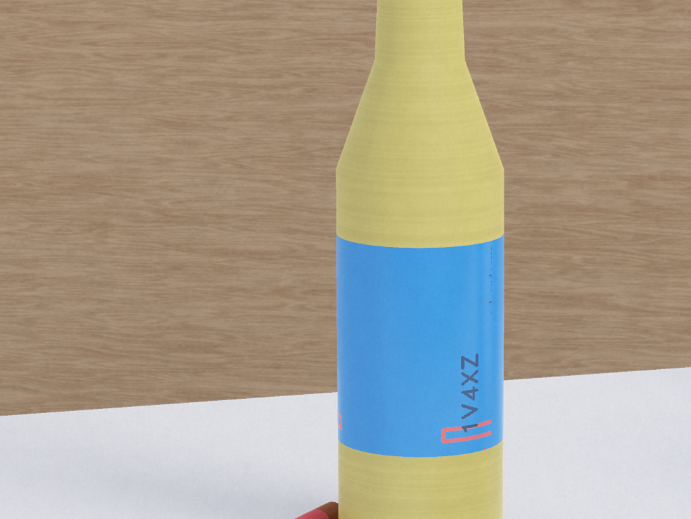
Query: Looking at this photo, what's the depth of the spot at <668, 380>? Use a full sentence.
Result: The spot at <668, 380> has a depth from the camera of 52.9 inches.
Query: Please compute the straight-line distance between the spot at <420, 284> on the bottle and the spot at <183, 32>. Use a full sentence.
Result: In the real scene, the spot at <420, 284> on the bottle and the spot at <183, 32> are separated by 121 inches, point to point.
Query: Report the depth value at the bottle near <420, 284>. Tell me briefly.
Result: The bottle near <420, 284> is at a depth of 40.9 inches.
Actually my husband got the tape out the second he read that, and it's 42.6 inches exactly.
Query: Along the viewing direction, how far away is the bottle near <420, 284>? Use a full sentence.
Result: The range from the camera to the bottle near <420, 284> is 42.6 inches.
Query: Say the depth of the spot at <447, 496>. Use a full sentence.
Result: Along the camera's viewing axis, the spot at <447, 496> is 43.2 inches out.
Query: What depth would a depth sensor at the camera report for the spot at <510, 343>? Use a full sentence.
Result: The camera is separated from the spot at <510, 343> by 167.2 inches.
